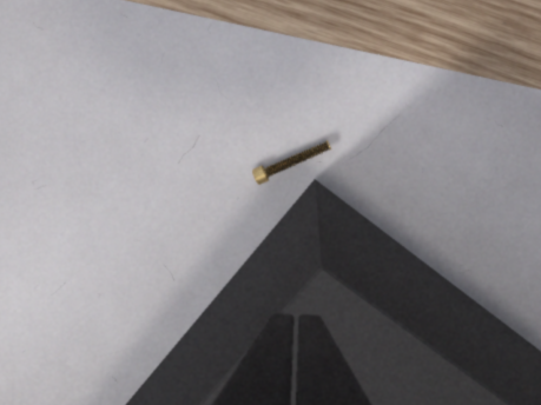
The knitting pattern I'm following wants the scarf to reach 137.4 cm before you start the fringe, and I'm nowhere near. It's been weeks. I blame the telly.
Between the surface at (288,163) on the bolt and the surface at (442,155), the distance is 6.9 cm.
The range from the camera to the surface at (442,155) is 26.3 cm.
